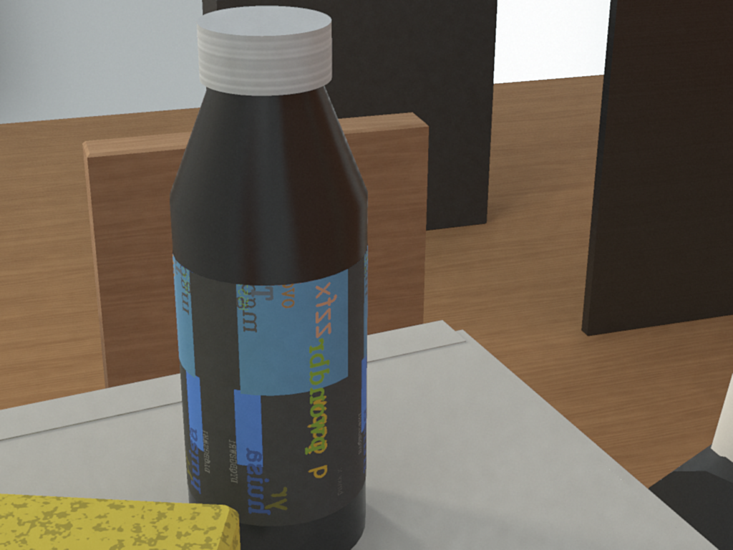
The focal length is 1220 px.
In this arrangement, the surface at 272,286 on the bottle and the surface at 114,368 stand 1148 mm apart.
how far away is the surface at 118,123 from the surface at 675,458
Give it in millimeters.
About 2169 mm.
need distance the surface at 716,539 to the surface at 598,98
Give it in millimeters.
About 3537 mm.
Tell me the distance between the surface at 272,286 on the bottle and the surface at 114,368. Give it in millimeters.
1148 mm.
